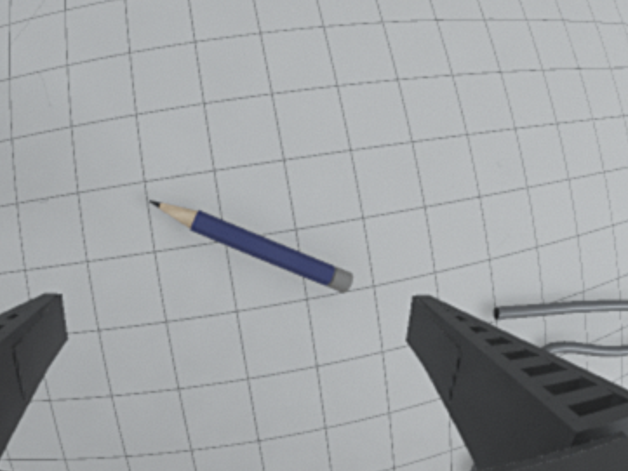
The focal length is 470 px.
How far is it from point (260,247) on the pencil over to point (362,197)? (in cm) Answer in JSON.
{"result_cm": 5.6}
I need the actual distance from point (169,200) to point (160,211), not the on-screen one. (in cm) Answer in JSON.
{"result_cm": 0.6}
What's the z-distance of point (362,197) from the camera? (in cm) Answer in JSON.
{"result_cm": 22.2}
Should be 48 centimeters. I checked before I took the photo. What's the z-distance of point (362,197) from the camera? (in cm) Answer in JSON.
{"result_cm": 48}
